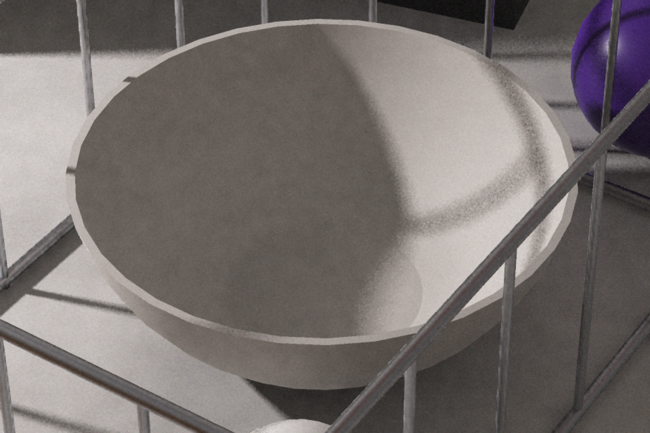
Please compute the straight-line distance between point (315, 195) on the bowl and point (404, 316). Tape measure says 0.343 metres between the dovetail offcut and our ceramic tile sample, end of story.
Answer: ~0.068 metres
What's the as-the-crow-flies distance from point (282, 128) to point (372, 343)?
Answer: ~0.154 metres
